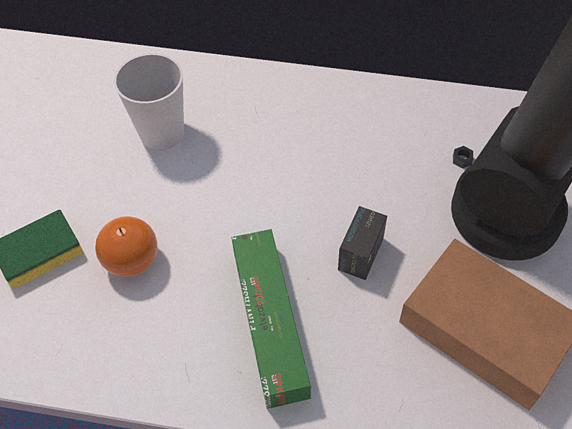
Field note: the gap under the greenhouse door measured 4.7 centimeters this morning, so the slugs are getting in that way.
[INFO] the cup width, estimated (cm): 8
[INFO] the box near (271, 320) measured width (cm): 5
